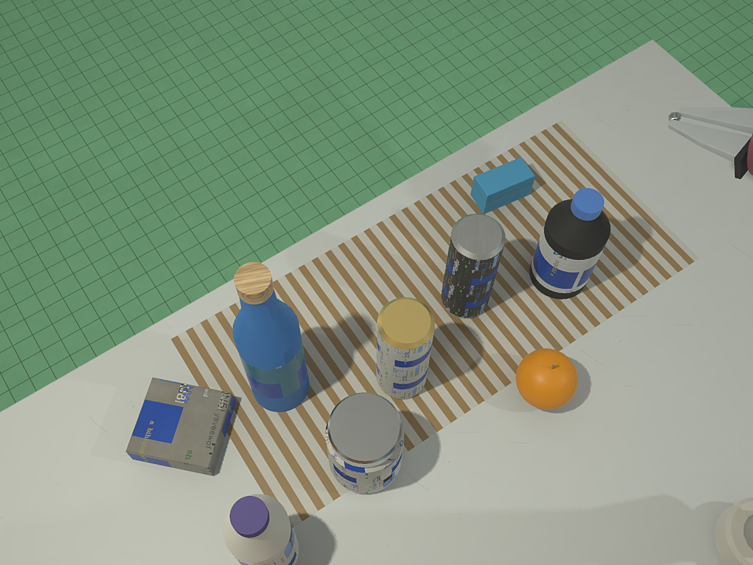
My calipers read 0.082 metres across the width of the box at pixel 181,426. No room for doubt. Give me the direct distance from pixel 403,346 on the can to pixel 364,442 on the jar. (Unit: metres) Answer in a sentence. It comes to 0.085 metres.
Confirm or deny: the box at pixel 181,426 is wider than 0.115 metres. No
